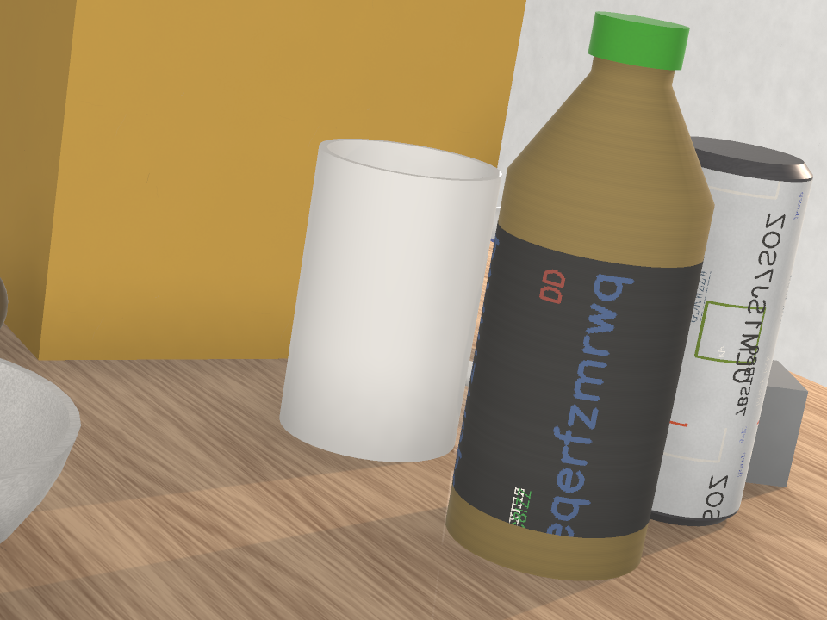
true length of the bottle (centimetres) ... 18
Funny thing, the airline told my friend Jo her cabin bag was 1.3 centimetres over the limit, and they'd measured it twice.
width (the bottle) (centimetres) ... 6.6
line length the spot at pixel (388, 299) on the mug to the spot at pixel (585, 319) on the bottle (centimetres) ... 10.6
